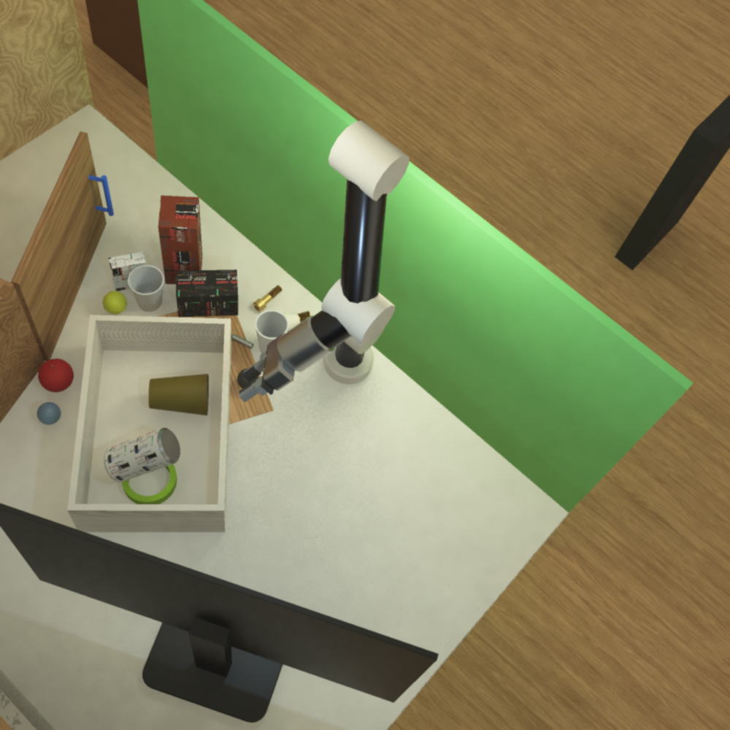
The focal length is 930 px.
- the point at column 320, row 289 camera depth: 2.34 metres
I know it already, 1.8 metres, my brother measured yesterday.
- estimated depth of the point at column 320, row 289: 1.8 metres
